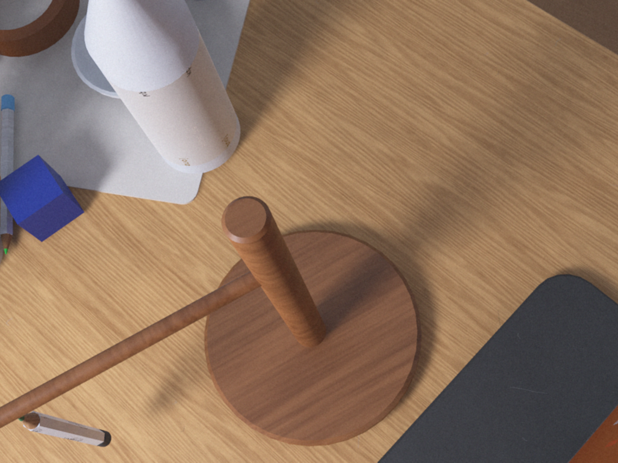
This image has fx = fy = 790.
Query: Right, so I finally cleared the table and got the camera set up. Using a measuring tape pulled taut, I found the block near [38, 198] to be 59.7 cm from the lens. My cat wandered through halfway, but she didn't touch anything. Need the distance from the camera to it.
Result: 59.7 cm
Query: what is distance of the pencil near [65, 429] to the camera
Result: 46.9 cm
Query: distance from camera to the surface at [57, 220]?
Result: 62 cm
